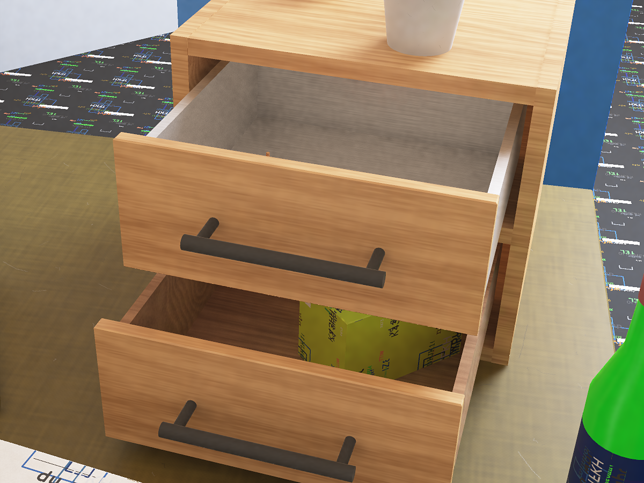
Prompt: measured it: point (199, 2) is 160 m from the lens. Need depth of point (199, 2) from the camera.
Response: About 159.2 centimetres, going by the photo. Is 160 m a typo?

